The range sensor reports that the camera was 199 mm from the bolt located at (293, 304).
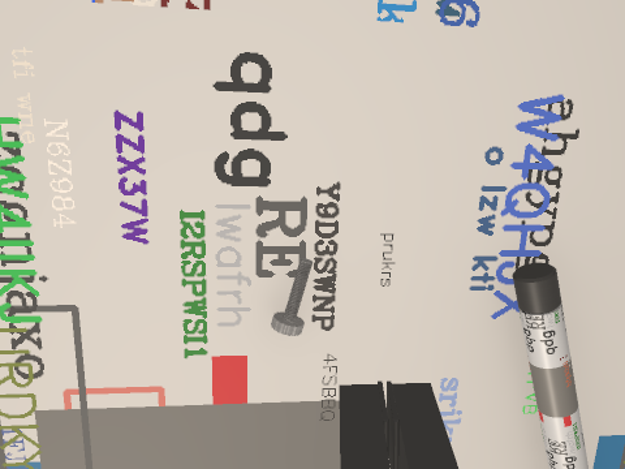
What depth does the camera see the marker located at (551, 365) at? About 207 mm.
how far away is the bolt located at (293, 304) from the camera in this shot 199 mm.
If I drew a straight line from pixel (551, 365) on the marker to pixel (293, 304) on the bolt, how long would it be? About 103 mm.
